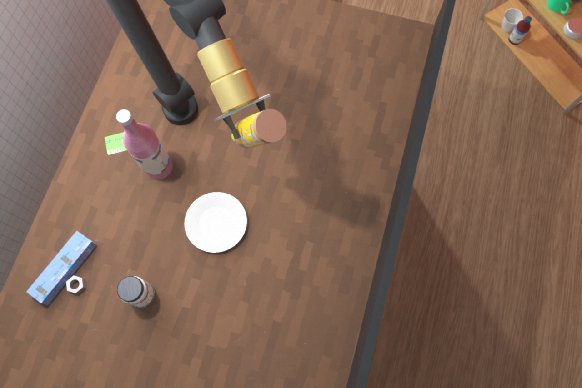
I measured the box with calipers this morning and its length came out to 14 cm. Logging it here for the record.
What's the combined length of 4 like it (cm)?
That comes to 56 cm.
